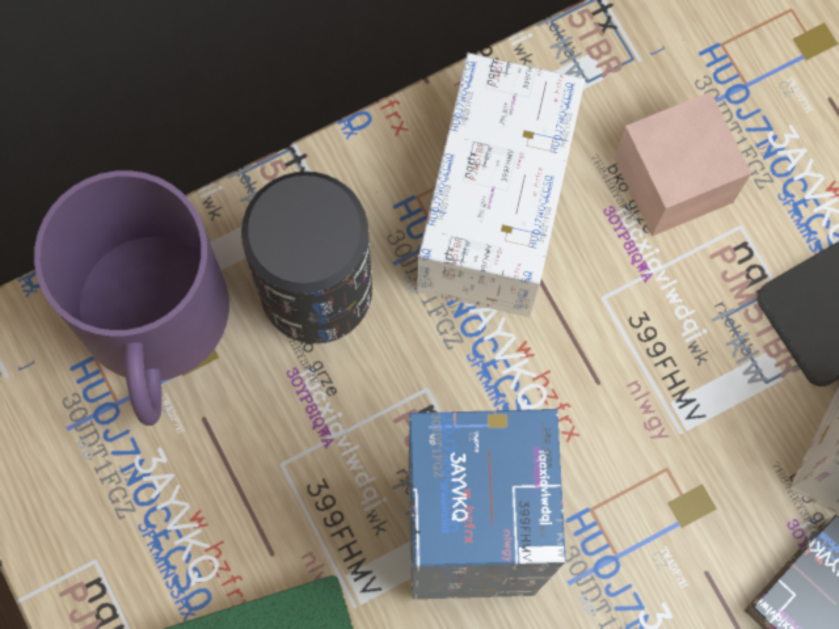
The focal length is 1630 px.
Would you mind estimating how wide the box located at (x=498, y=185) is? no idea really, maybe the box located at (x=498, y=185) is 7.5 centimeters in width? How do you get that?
Depth ≈ 89.9 cm
Endpoints: (439, 171), (558, 198)
Span in the image = √((558 − 439)² + (198 − 171)²) = 122 px
Physical span = depth × span in the image ÷ focal length = 89.9 × 122 ÷ 1630 = 6.7 cm
